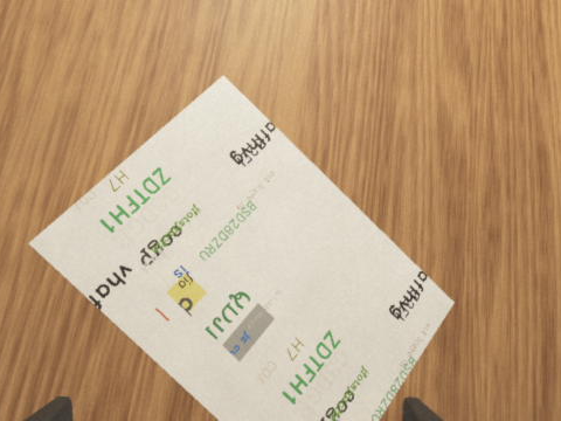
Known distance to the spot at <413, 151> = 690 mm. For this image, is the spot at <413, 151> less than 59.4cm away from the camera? No.
